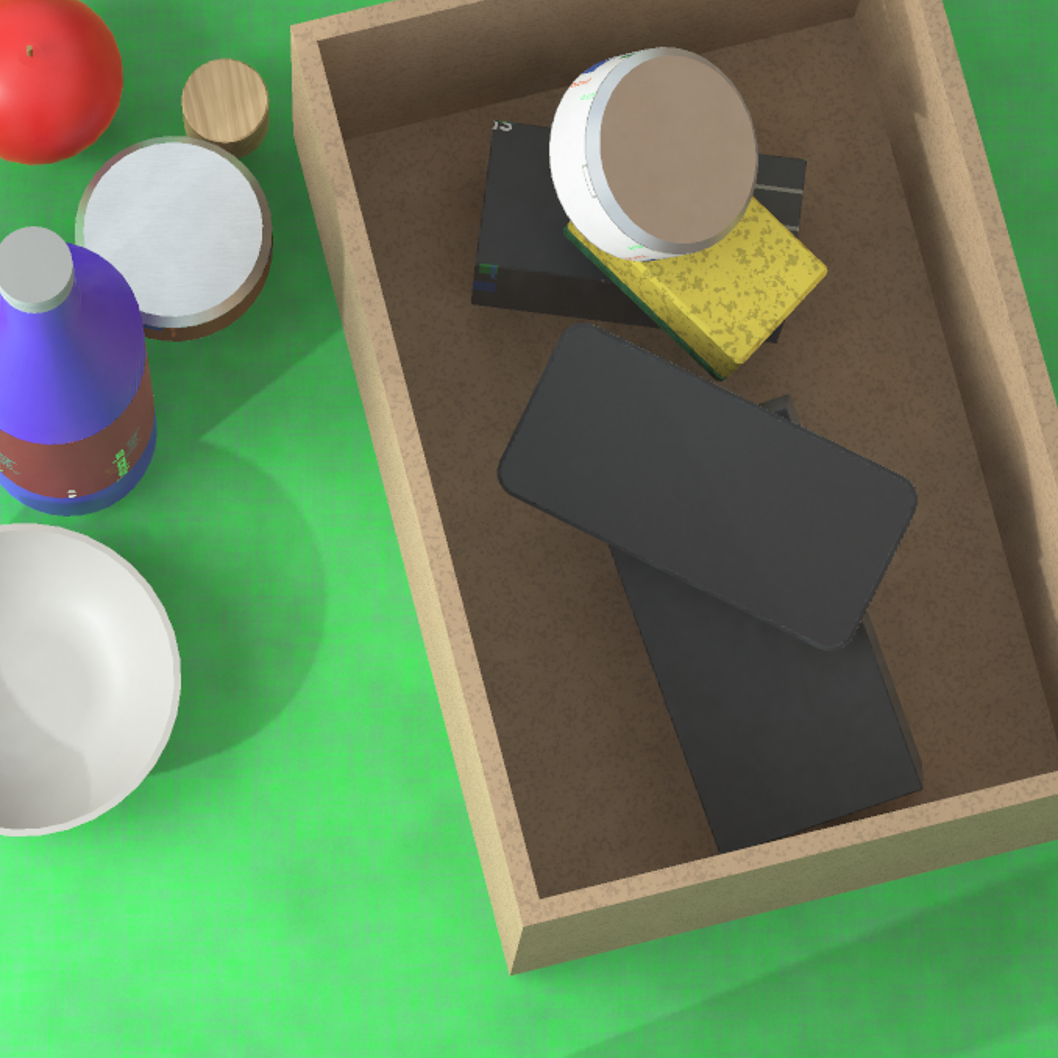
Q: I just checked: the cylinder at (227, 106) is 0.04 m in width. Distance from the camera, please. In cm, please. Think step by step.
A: True span = 4.0 cm (from the question)
Endpoints: (184, 86), (269, 122)
Apparent span = sqrt((269 - 184)**2 + (122 - 86)**2) = 92 px
Focal length ~ 5610 px
Depth = focal length * true span / apparent span = 5610 * 4.0 / 92 = 243.9 cm
